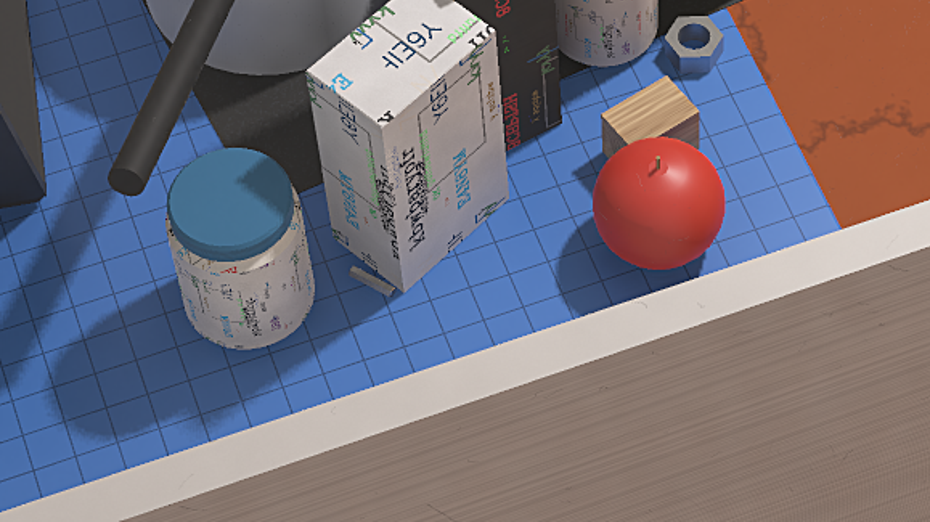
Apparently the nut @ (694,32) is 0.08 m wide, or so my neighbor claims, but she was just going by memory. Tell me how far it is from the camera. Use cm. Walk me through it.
Real size ~ 3.5 cm
Opposite edges: (665, 44), (721, 44)
Size in pixels = 721 - 665 = 56 px
Focal length ~ 3050 px
Distance from the camera = focal length * real size / size in pixels = 3050 * 3.5 / 56 = 190.6 cm
